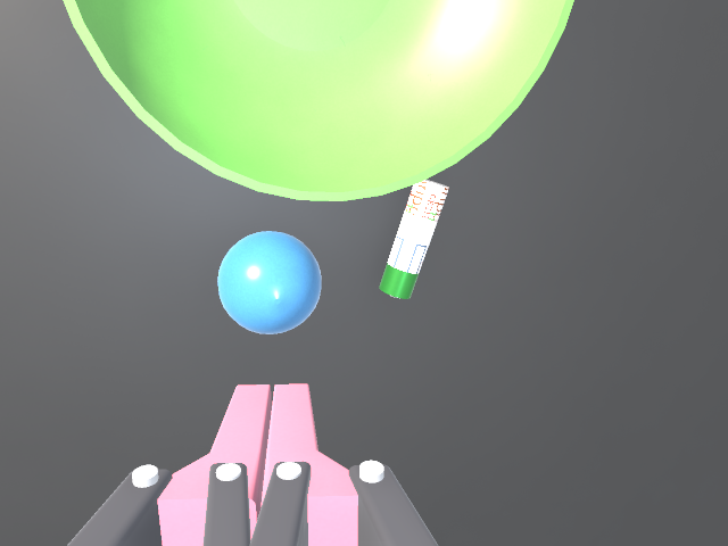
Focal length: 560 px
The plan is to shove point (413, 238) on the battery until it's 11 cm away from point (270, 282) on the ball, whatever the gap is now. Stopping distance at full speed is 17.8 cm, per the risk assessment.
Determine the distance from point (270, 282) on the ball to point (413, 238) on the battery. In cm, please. Roughly 6.8 cm
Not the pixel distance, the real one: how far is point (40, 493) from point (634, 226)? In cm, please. Roughly 29.9 cm
